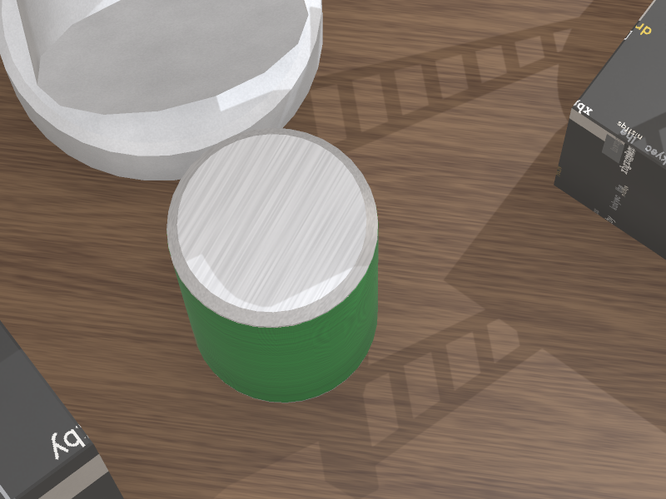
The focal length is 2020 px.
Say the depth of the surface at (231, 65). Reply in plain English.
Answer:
Estimated at 760 mm.
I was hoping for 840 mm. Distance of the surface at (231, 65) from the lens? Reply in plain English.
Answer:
760 mm from the camera.
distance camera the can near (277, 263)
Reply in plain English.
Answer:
About 696 mm.
